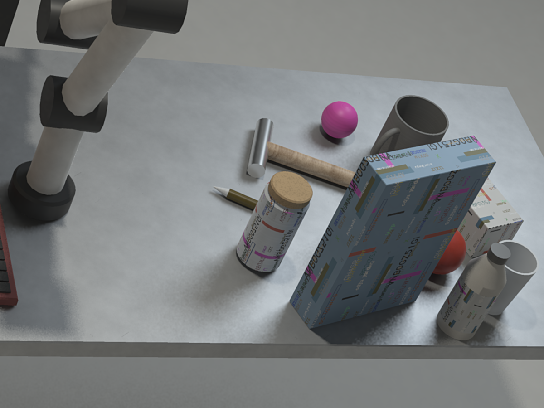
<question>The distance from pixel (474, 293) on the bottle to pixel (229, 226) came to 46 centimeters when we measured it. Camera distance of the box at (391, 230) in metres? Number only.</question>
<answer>3.2</answer>
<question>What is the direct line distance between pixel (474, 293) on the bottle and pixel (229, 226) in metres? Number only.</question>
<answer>0.46</answer>
